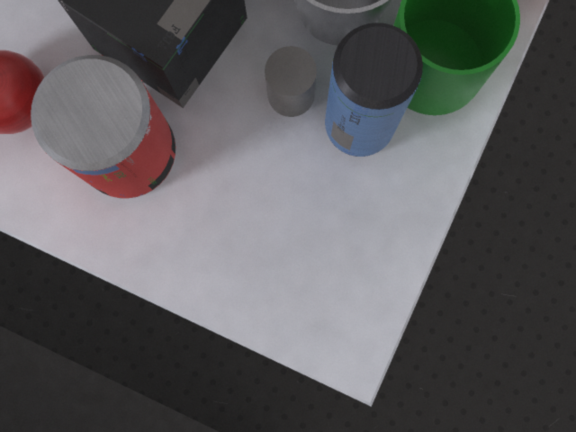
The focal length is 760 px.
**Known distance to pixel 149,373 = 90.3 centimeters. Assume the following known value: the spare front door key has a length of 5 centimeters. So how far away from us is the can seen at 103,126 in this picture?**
33.4 centimeters

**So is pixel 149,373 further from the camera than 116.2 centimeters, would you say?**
no

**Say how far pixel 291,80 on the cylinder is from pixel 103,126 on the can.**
9.7 centimeters

